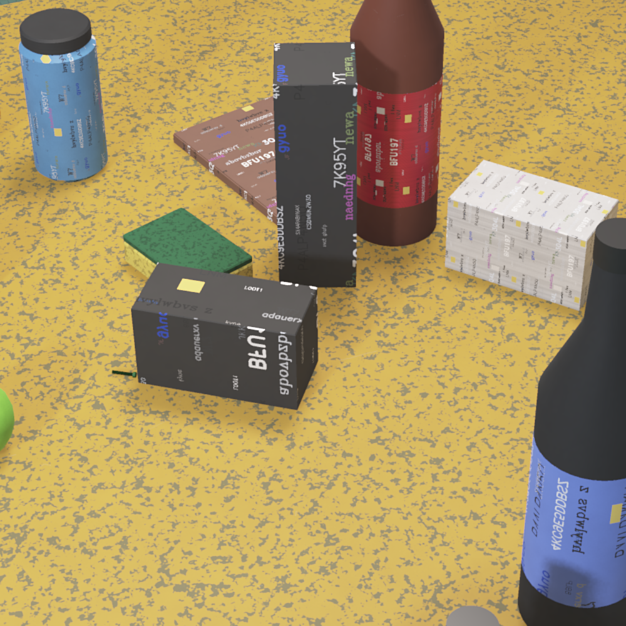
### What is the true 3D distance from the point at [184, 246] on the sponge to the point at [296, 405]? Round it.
20 cm

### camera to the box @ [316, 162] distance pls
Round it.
128 cm

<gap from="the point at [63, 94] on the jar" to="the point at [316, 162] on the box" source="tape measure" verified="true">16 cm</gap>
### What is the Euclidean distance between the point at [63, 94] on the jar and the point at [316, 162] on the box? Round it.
16 cm

